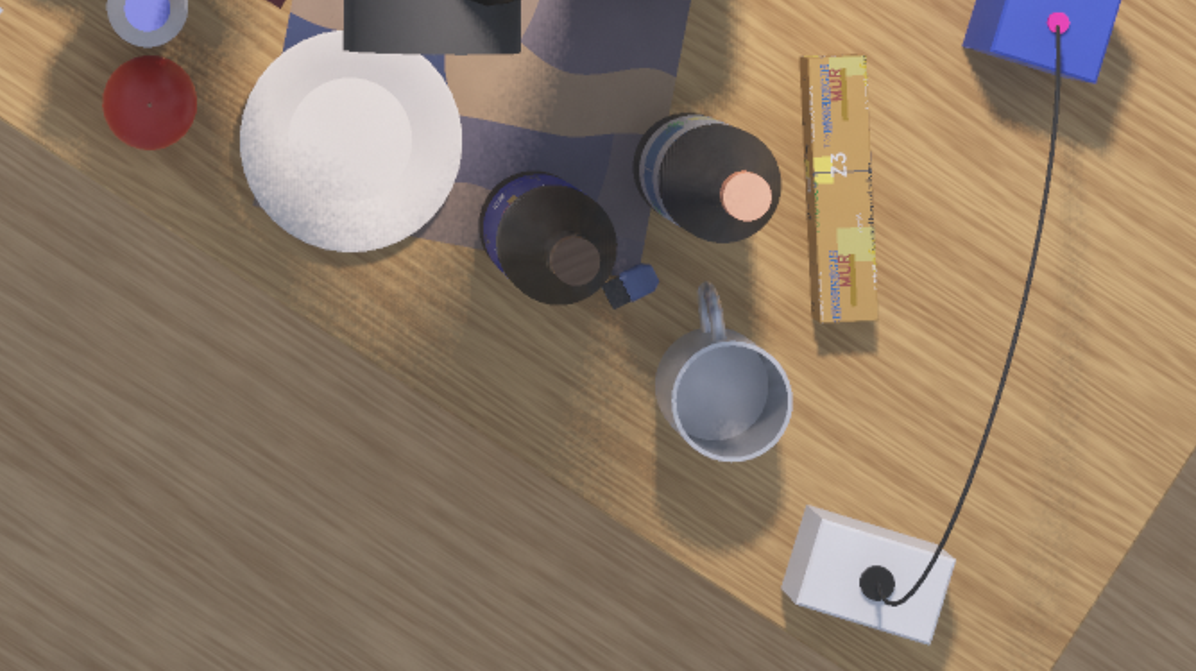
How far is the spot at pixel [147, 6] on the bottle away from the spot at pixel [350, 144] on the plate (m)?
0.24 m.
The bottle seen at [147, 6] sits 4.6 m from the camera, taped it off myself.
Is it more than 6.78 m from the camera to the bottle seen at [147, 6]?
No.
